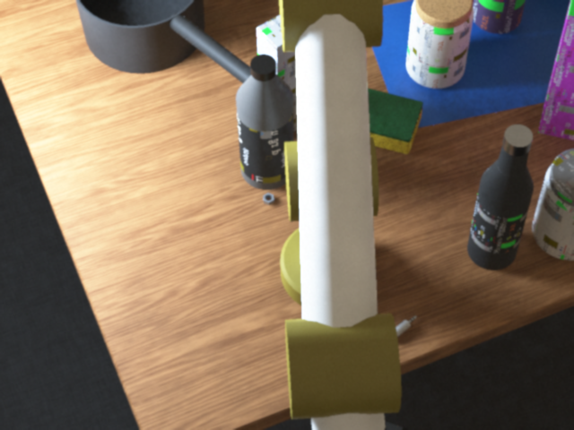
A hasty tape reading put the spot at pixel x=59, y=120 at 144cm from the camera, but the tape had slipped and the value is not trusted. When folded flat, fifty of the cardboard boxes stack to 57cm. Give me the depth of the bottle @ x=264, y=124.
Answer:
The camera sees the bottle @ x=264, y=124 at a depth of 150cm.
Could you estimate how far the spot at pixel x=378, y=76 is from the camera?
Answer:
Along the camera's viewing axis, the spot at pixel x=378, y=76 is 171cm out.
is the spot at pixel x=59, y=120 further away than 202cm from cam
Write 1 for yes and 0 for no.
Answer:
0
